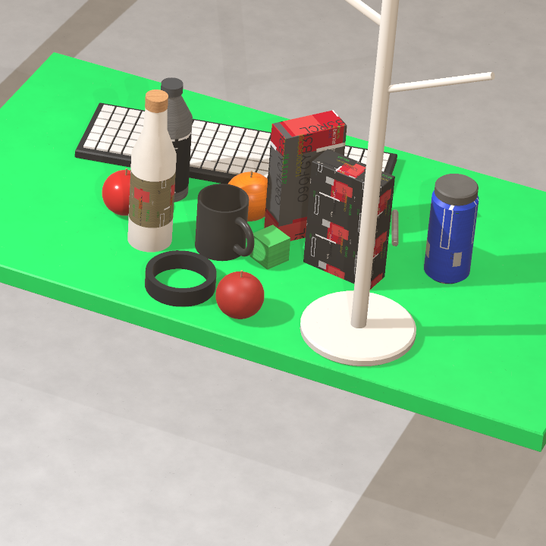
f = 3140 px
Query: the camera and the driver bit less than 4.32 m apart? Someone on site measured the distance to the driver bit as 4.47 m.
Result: no
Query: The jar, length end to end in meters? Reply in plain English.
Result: It's 0.16 m long.
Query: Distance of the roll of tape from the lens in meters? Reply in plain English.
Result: The depth is 4.31 m.
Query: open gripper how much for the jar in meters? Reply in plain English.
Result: 0.06 m wide.
